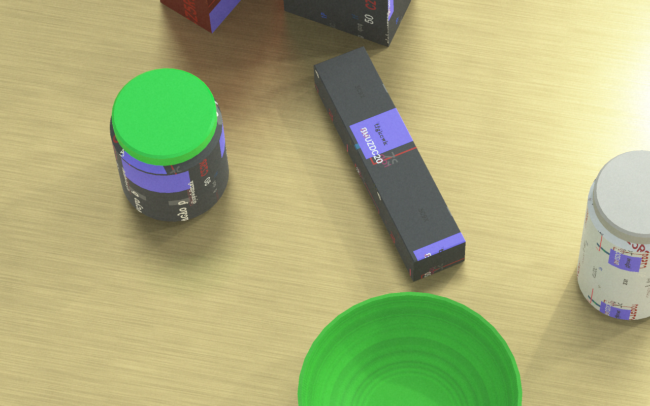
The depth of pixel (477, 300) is 1.8m.
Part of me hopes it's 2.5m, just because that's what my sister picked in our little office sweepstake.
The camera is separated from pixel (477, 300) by 1.8m.
